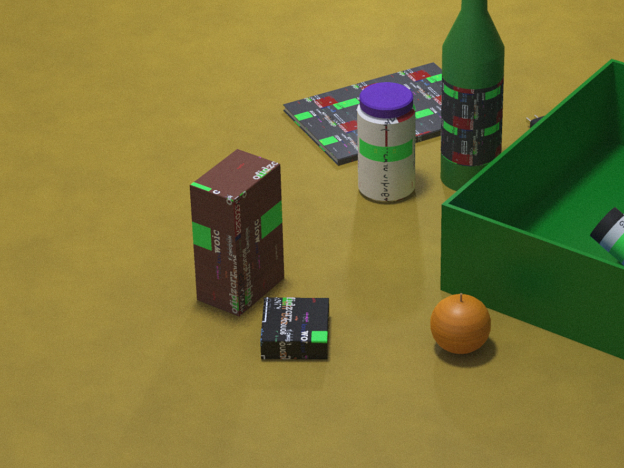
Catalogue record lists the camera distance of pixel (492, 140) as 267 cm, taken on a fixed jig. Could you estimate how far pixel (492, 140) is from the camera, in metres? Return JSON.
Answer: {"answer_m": 2.67}
